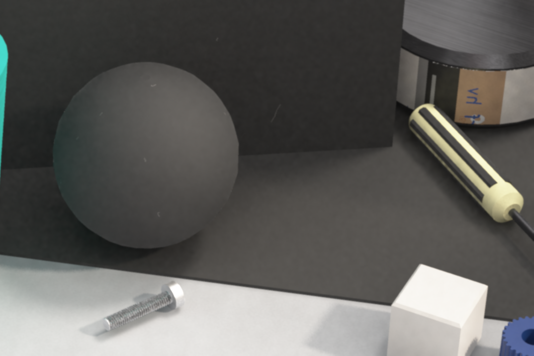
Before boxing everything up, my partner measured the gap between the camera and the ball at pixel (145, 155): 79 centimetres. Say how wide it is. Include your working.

Distance from the camera = 79.0 cm (as stated)
Edges: (53, 155), (237, 155)
Span in pixels = 237 - 53 = 184 px
Focal length ~ 1870 px
Real span = distance from the camera * span in pixels / focal length = 79.0 * 184 / 1870 = 7.8 cm
